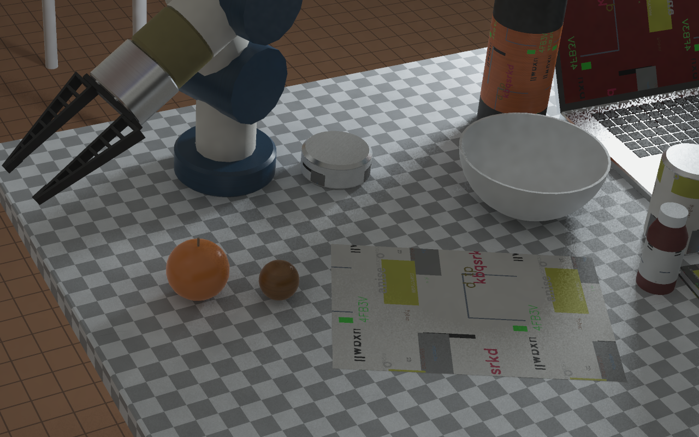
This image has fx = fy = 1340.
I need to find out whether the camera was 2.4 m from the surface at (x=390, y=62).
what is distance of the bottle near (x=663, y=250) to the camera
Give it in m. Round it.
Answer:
1.4
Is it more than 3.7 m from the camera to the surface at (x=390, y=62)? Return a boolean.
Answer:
False
